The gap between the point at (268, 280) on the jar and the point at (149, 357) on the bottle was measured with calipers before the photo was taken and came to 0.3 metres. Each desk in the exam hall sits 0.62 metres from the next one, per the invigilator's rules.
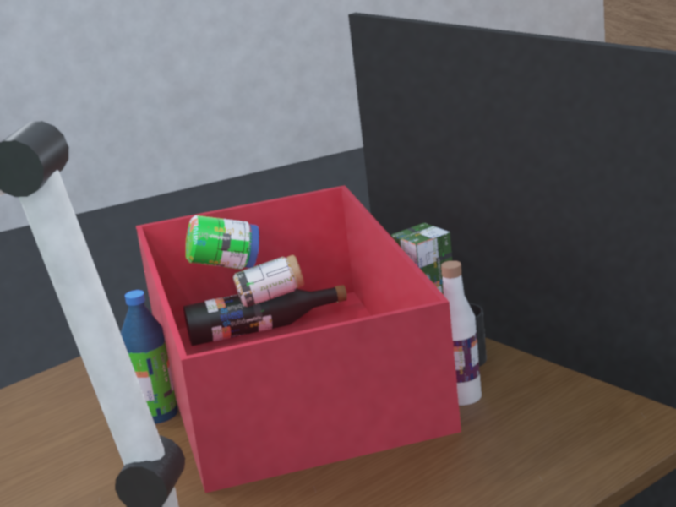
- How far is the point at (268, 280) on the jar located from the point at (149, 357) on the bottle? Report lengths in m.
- 0.3 metres
